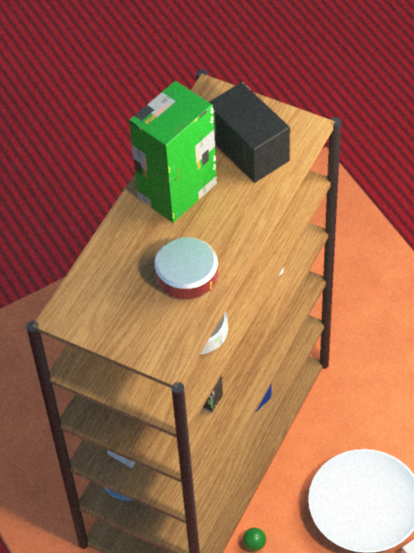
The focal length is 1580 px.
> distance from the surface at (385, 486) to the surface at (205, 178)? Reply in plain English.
Looks like 2.5 ft.
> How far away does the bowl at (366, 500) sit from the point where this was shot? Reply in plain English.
8.9 ft from the camera.
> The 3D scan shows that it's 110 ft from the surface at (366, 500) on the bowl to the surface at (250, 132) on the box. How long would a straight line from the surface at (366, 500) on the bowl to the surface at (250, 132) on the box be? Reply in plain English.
110 ft can't be right. It looks like about 2.6 ft.
